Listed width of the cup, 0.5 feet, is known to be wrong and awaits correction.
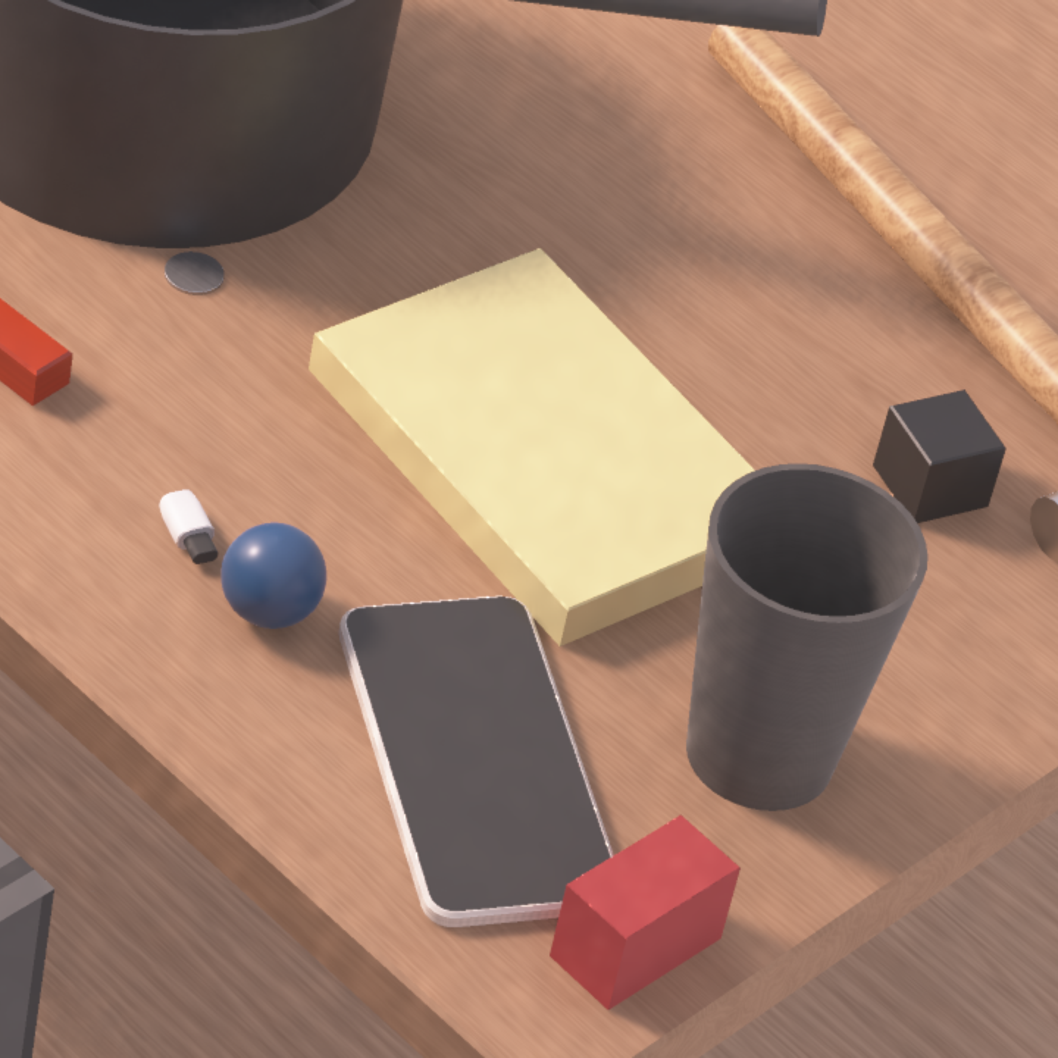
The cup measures 0.2 feet across.
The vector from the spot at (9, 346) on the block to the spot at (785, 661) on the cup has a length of 1.2 feet.
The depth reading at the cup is 5.9 feet.
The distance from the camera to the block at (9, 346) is 6.5 feet.
